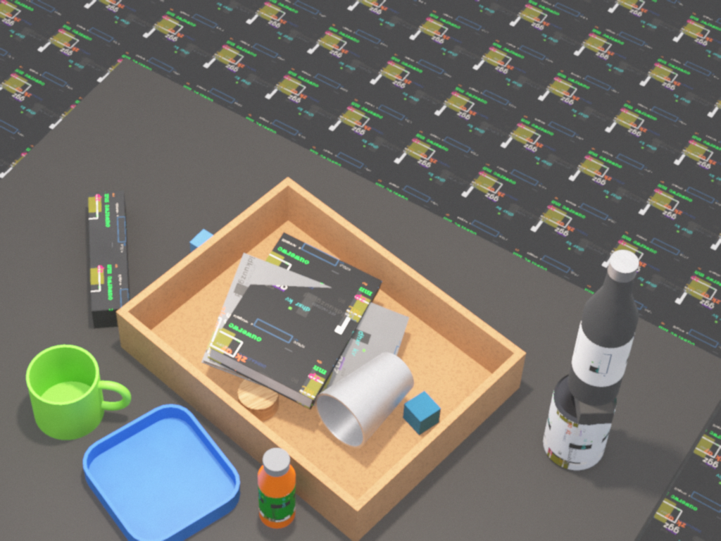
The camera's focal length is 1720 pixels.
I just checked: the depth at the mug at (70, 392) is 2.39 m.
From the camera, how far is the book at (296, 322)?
About 2.38 m

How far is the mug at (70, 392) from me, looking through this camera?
2.39 m

